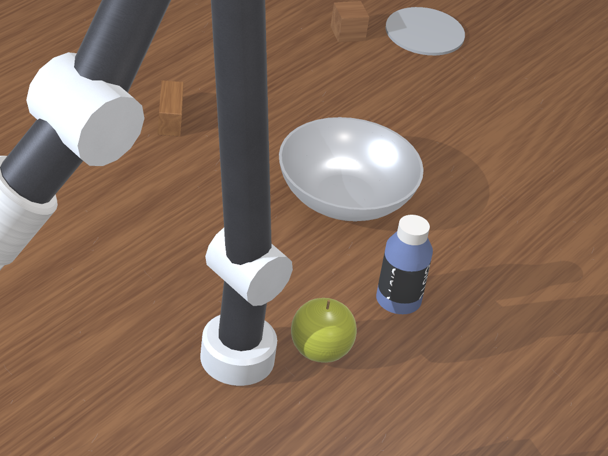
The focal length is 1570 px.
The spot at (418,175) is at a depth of 1663 millimeters.
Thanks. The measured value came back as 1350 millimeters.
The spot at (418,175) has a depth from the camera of 1350 millimeters.
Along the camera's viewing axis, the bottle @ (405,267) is 1233 millimeters out.
